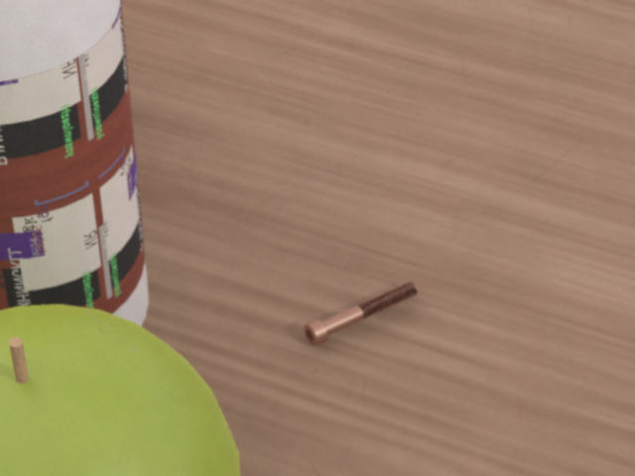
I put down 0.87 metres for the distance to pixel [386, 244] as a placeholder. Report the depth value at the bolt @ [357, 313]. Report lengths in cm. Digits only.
41
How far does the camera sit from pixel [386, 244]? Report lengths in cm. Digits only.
43.5
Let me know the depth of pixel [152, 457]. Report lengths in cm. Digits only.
29.8
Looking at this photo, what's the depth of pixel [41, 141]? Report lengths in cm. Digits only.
34.7
